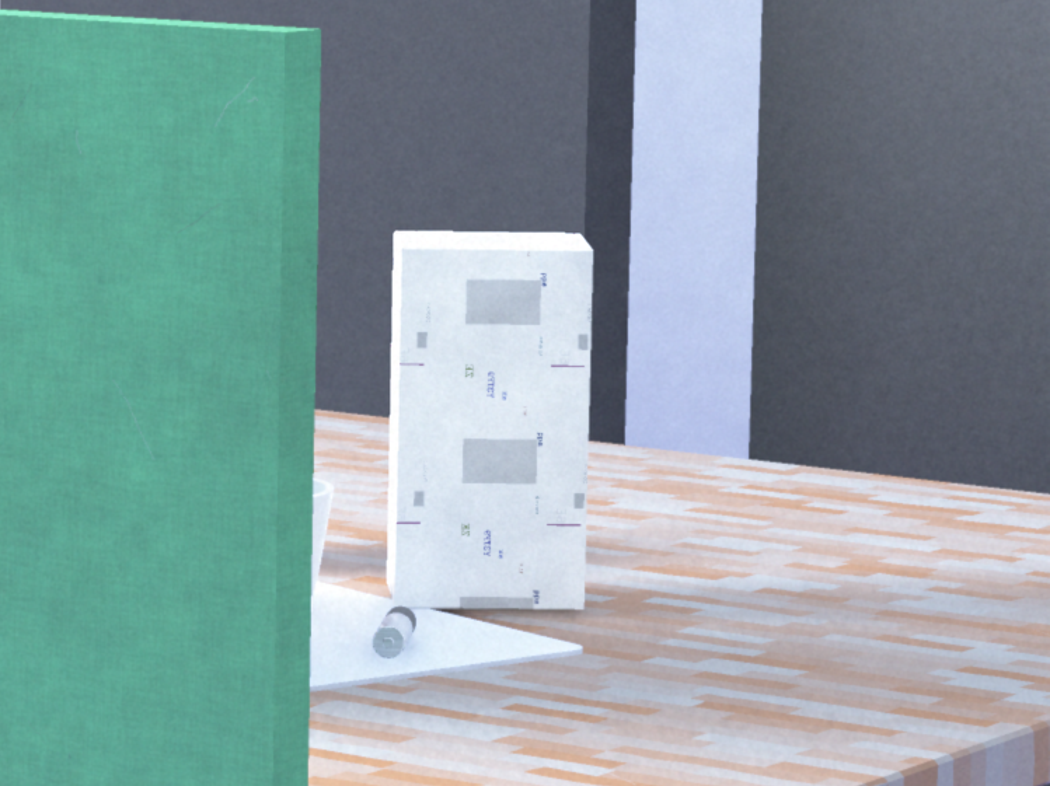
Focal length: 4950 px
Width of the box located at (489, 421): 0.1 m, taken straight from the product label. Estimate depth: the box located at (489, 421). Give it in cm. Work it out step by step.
Real size ≈ 10.0 cm (as stated)
Edge pixels: (392, 419), (588, 422)
Size in the image = √((588 − 392)² + (422 − 419)²) = 196 px
Distance from the camera = focal length × real size / size in the image = 4950 × 10.0 / 196 = 252.6 cm
